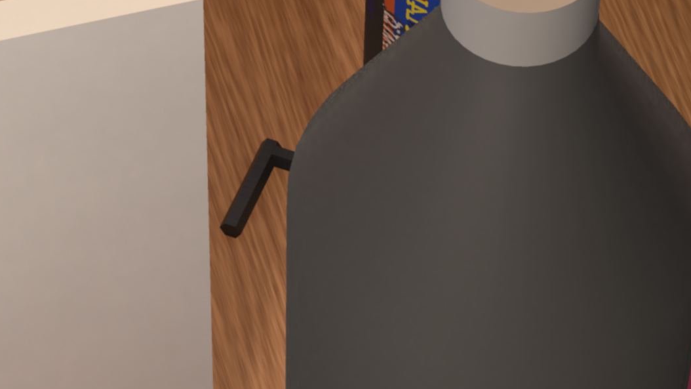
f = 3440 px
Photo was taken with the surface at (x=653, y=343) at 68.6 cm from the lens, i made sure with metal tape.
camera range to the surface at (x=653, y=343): 68.6 cm
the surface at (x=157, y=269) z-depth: 82.5 cm
